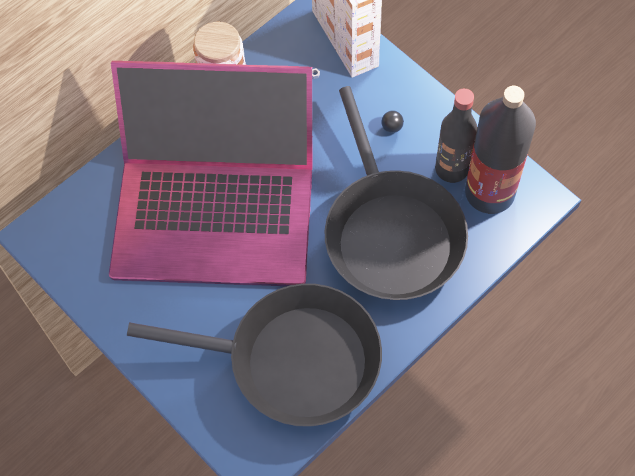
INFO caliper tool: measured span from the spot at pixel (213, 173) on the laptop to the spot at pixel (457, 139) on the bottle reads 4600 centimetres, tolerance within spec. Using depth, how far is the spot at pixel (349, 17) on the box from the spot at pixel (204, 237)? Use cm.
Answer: 45 centimetres
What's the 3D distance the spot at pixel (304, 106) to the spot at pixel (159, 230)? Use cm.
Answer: 32 centimetres
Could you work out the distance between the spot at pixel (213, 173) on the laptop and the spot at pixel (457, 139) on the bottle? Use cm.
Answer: I think there's been a mix-up: it looks like 43 centimetres, not 4600 centimetres.
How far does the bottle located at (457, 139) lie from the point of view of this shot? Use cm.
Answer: 185 centimetres
